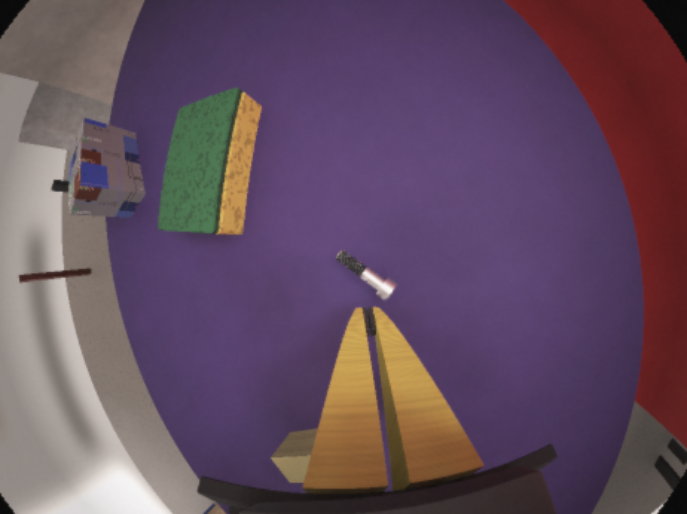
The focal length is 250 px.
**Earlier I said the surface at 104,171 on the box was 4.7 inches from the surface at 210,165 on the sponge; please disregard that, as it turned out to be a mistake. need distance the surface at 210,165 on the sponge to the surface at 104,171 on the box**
~6.2 inches

